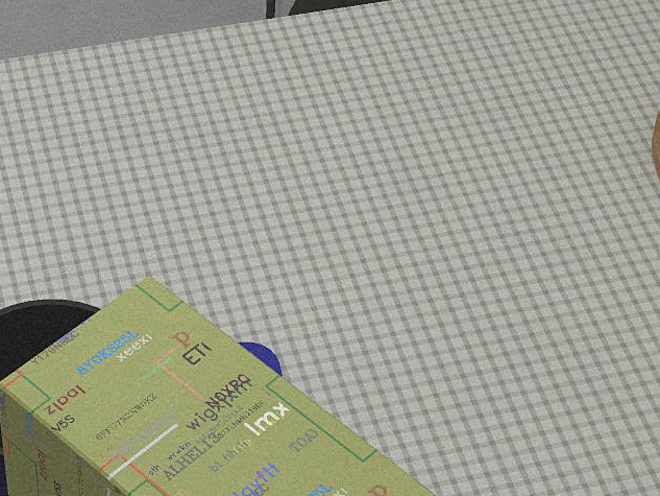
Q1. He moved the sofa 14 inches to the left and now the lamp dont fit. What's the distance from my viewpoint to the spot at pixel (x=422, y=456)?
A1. 35.4 inches

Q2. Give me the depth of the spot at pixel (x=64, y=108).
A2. 41.1 inches

